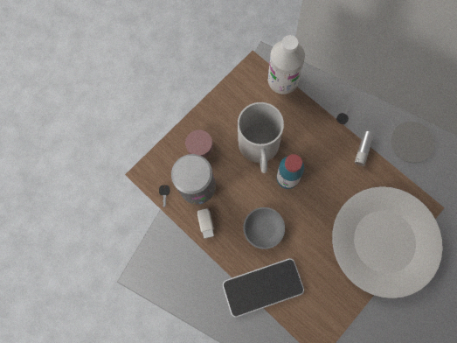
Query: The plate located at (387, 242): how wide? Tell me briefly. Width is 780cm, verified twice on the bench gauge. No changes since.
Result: 780cm can't be right. It looks like about 20.9cm.
